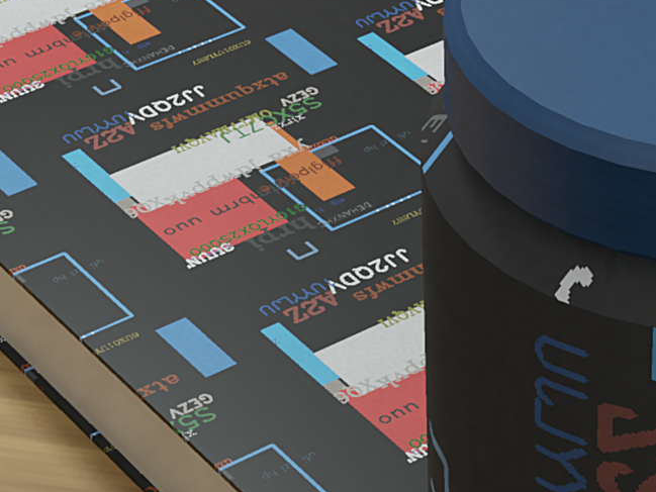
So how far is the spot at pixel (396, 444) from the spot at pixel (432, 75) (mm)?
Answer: Between the spot at pixel (396, 444) and the spot at pixel (432, 75), the distance is 98 millimetres.
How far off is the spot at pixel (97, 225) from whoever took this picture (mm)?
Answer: The camera is separated from the spot at pixel (97, 225) by 497 millimetres.
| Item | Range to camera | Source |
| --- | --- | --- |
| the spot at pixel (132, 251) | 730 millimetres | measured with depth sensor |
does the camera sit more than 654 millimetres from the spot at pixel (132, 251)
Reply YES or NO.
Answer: YES
